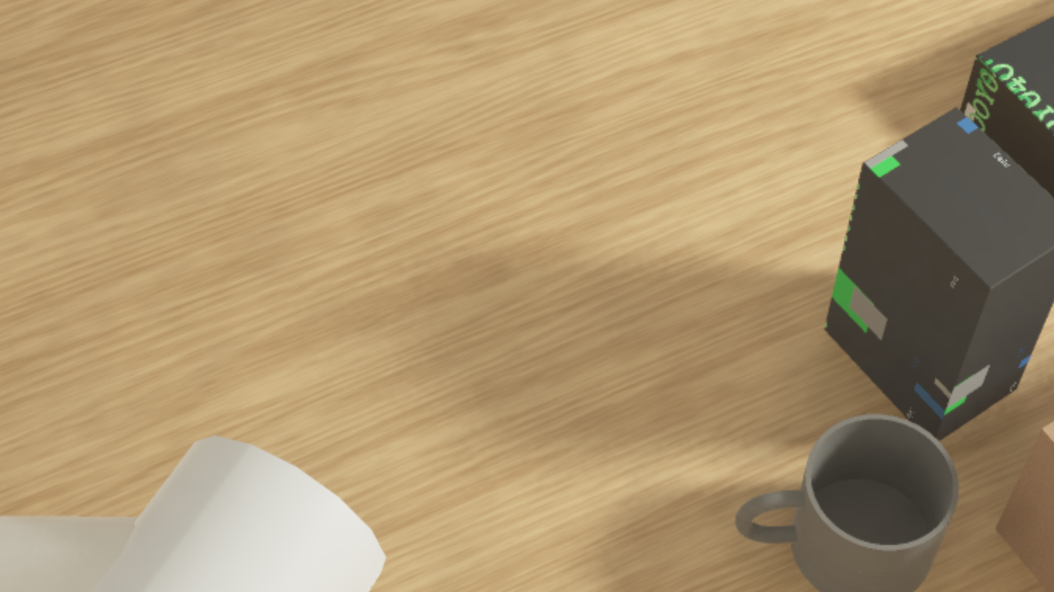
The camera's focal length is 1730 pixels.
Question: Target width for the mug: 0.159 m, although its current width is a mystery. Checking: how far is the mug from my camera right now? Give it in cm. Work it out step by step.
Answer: Physical span ≈ 8.8 cm
Endpoints: (807, 463), (934, 555)
Span in pixels = √((934 − 807)² + (555 − 463)²) = 157 px
Distance from the camera = focal length × physical span ÷ span in pixels = 1730 × 8.8 ÷ 157 = 97.0 cm
